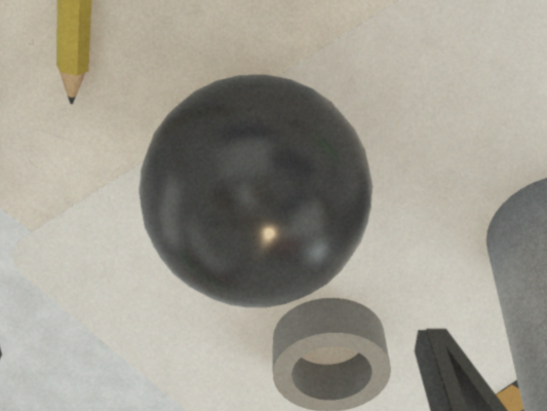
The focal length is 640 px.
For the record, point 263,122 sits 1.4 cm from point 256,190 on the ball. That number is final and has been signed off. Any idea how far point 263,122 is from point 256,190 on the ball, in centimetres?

1.4

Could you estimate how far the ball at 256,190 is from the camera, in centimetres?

12.4

